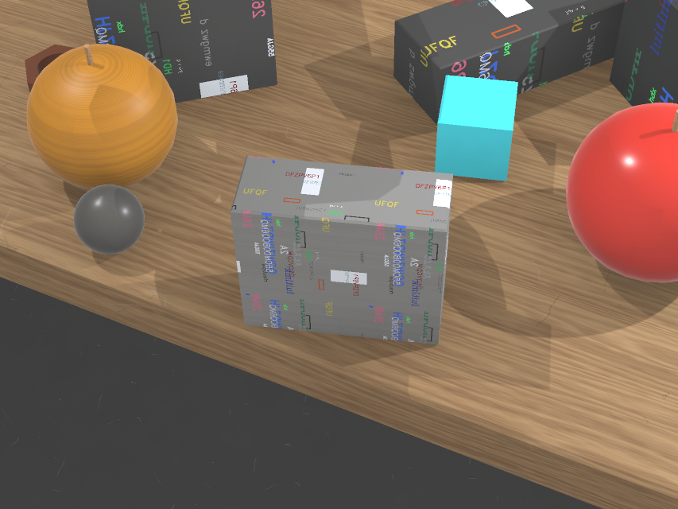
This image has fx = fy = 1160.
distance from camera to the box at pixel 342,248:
0.452 m
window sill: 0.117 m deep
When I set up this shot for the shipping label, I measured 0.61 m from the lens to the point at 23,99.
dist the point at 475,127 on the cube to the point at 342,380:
0.137 m
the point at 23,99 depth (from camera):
0.61 m
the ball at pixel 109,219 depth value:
0.513 m
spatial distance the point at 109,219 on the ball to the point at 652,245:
0.234 m
